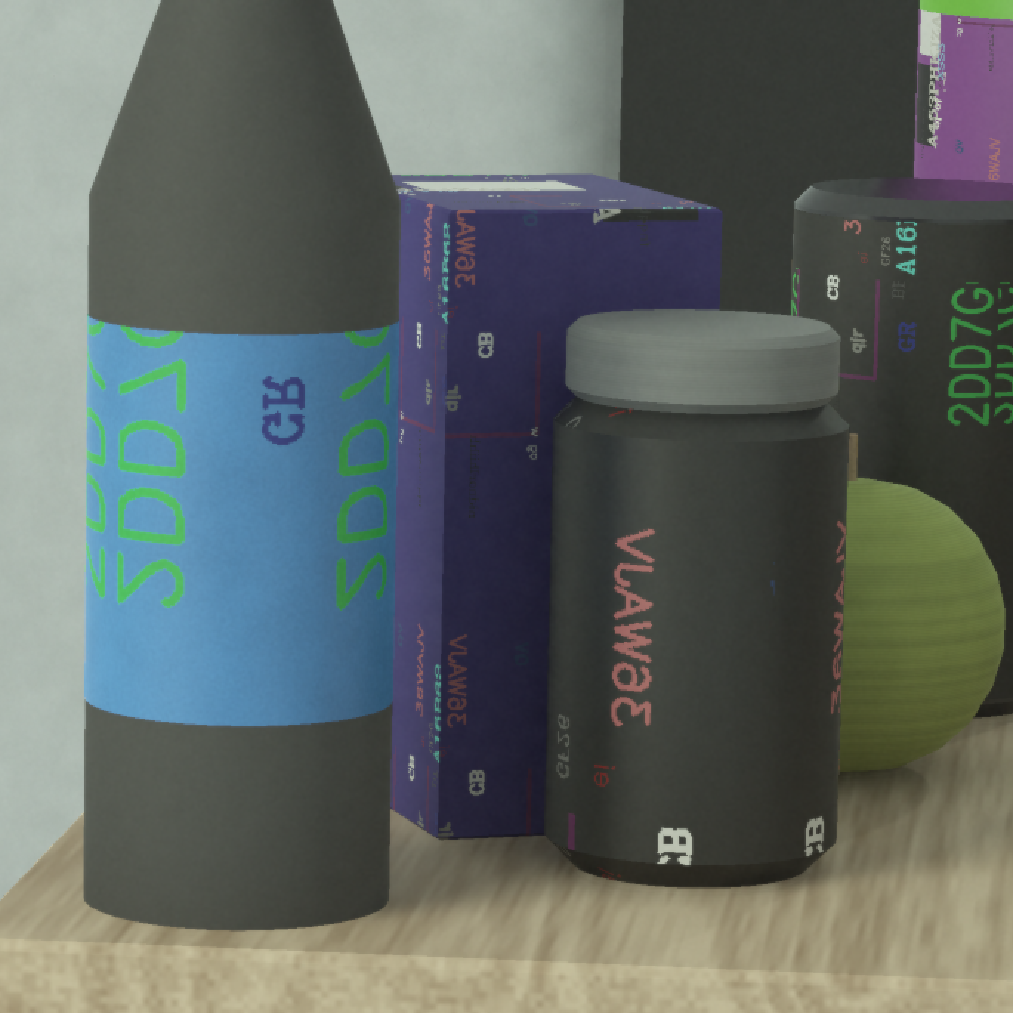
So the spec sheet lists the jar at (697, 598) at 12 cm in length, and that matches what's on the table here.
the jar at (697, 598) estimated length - 12 cm.
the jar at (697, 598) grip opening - 6 cm.
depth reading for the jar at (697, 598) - 115 cm.
